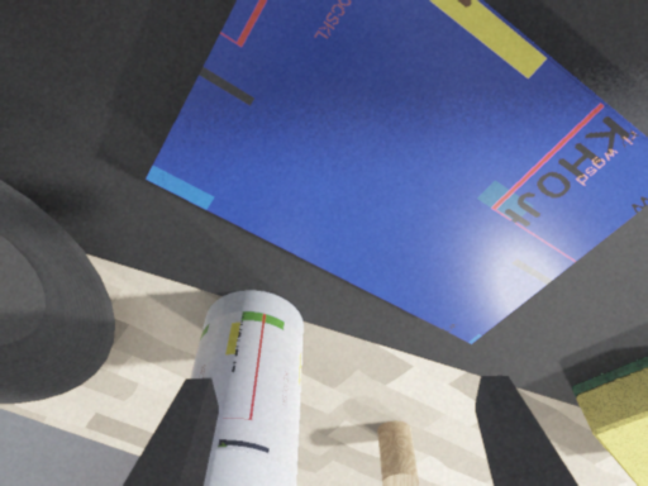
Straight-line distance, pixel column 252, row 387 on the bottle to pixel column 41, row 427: 1.952 m.
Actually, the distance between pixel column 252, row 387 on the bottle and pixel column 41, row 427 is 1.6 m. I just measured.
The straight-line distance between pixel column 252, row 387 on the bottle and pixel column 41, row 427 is 1.6 m.
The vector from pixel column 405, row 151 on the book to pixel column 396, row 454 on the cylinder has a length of 0.175 m.
